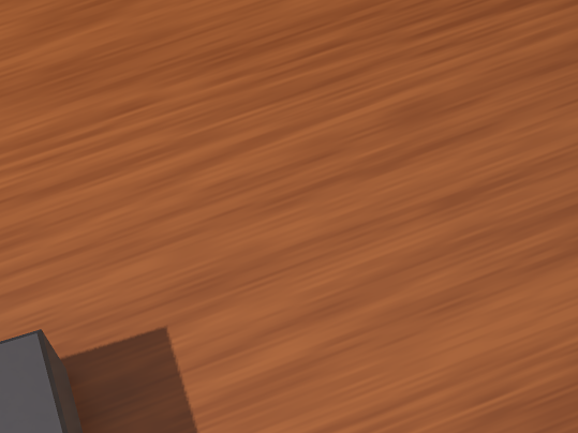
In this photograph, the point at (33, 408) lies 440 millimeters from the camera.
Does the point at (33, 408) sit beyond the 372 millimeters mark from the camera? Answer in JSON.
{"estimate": true}
